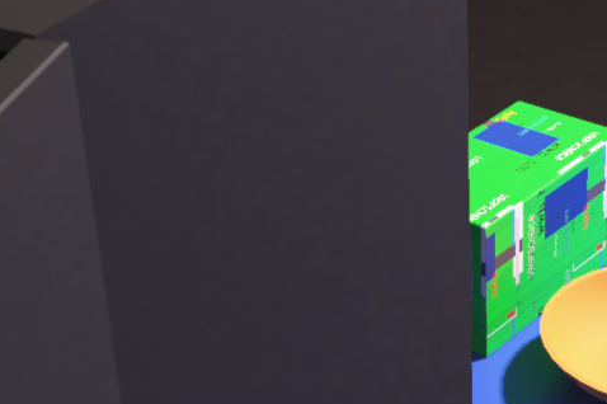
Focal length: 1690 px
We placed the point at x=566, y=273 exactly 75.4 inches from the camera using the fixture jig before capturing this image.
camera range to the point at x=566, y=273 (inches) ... 75.4
